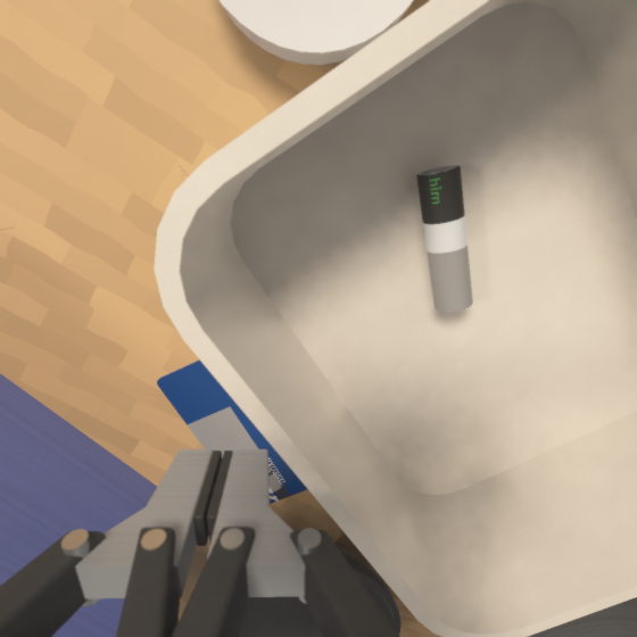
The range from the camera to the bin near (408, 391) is 18.1 centimeters.
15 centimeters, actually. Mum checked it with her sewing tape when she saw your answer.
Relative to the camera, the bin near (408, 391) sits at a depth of 15 centimeters.
